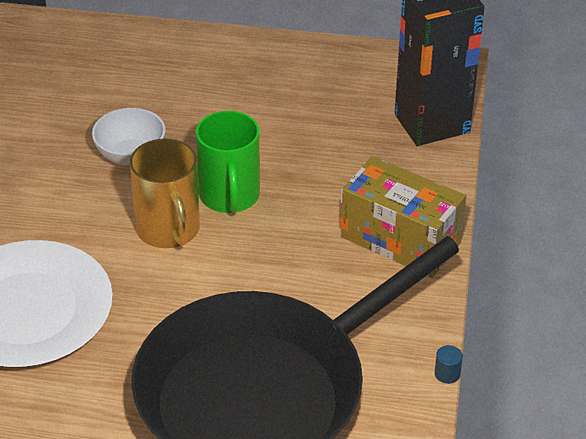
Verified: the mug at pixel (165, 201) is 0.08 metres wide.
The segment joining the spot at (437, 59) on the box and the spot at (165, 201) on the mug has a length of 0.4 metres.
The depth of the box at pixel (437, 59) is 1.89 metres.
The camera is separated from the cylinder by 1.65 metres.
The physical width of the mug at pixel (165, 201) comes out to 0.08 metres.
